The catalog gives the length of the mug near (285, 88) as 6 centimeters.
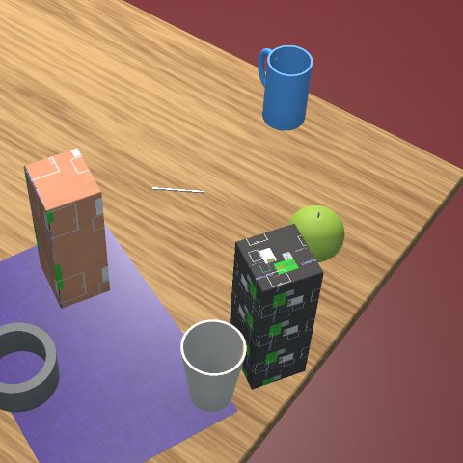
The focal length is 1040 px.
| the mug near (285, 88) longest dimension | 6 centimeters. |
